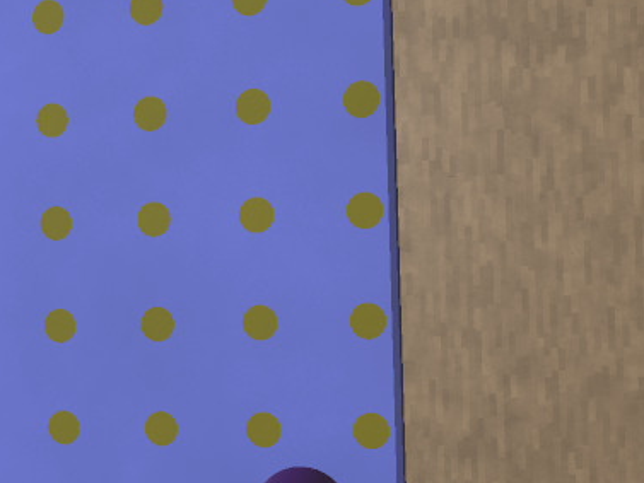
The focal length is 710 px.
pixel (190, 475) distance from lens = 0.213m
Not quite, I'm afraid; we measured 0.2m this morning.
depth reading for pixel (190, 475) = 0.2m
